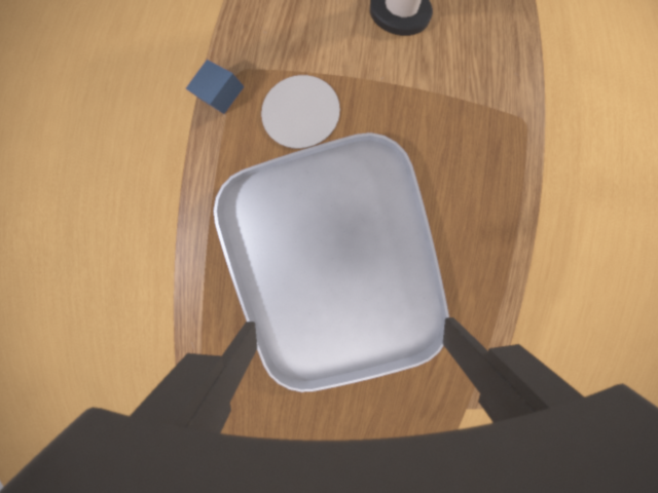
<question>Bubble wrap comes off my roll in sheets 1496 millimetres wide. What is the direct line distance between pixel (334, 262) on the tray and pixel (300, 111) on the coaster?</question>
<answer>201 millimetres</answer>
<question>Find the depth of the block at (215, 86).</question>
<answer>336 millimetres</answer>
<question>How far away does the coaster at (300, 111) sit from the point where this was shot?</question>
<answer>377 millimetres</answer>
